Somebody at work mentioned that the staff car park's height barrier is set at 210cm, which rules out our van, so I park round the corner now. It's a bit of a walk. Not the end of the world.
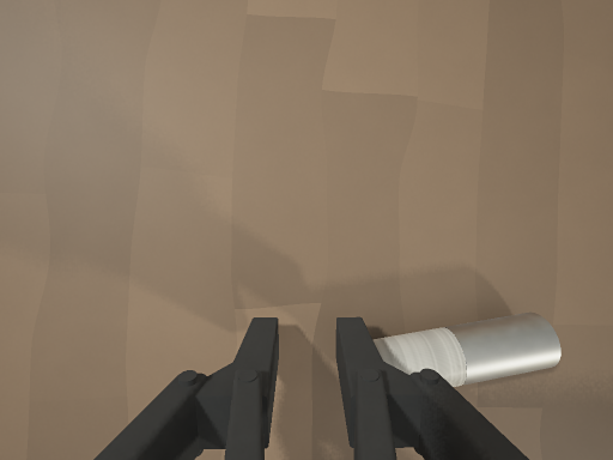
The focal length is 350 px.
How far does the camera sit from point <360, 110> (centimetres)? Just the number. 14
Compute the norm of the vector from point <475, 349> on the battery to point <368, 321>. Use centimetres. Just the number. 3.9
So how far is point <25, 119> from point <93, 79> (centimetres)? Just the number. 2.7
